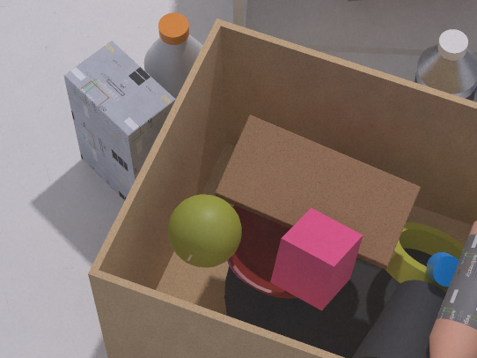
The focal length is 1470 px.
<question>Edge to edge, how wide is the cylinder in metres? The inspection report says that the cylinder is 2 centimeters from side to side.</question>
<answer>0.02 m.</answer>
